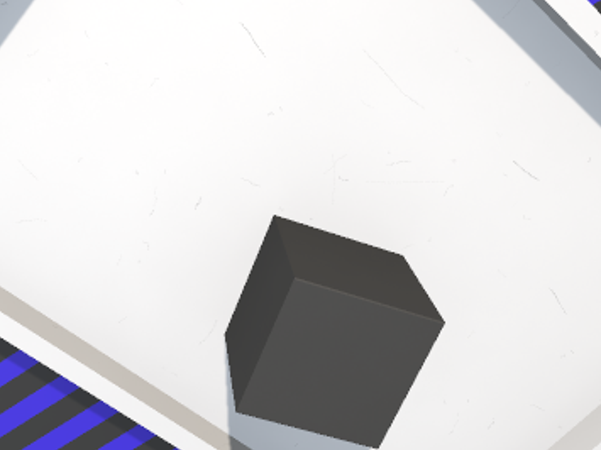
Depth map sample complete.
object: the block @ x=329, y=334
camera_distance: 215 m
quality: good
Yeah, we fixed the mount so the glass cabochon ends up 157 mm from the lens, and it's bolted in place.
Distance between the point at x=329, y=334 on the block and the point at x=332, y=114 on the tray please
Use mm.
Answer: 62 mm
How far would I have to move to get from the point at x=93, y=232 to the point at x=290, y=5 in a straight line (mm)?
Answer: 83 mm
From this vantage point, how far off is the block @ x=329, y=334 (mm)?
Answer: That 215 m doesn't fit this picture. I'd estimate 215 mm.
